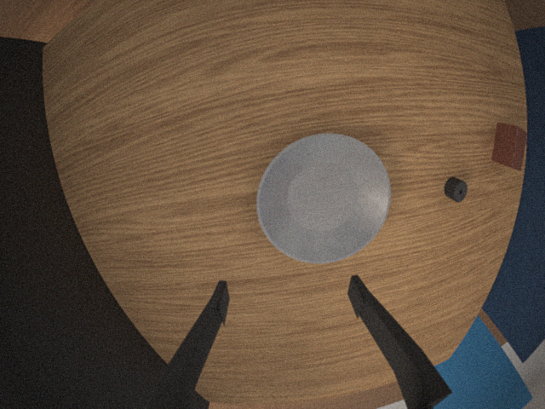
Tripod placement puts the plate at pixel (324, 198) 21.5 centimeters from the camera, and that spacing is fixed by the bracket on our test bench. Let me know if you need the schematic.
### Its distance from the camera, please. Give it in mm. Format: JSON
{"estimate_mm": 215}

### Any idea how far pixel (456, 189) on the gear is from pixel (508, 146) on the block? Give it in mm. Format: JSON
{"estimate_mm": 115}

